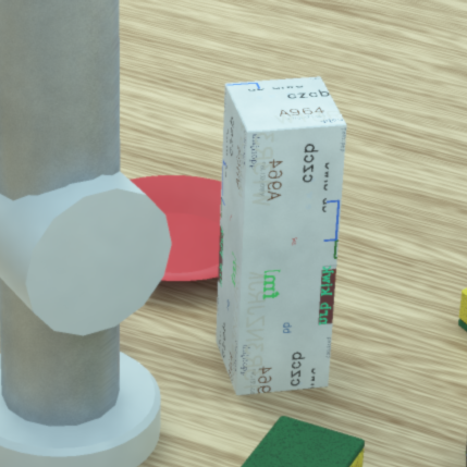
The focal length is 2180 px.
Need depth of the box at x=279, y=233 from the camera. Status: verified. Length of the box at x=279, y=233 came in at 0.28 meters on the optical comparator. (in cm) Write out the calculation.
Real size = 28.0 cm (your figure)
Edges: (275, 391), (286, 80)
Size in pixels = √((286 − 275)² + (391 − 80)²) = 311 px
Distance from the camera = focal length × real size ÷ size in pixels = 2180 × 28.0 ÷ 311 = 196.3 cm
